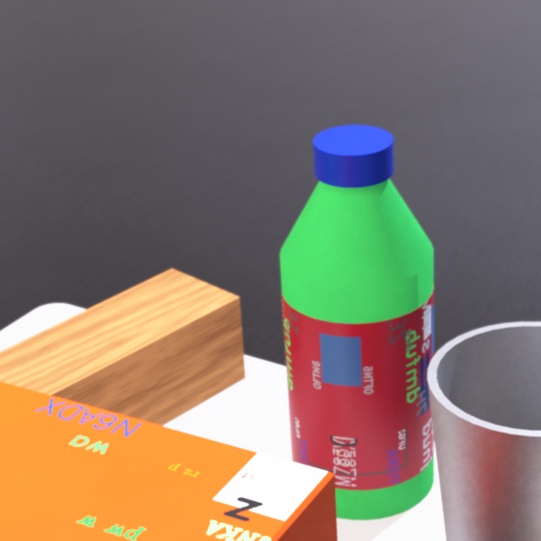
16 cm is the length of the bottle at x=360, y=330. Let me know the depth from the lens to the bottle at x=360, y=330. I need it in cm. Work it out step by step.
Real size ≈ 16.0 cm (as stated)
Opposite edges: (354, 125), (361, 520)
Apparent size = √((361 − 354)² + (520 − 125)²) = 395 px
Focal length ≈ 1430 px
Depth = focal length × real size / apparent size = 1430 × 16.0 / 395 = 57.9 cm
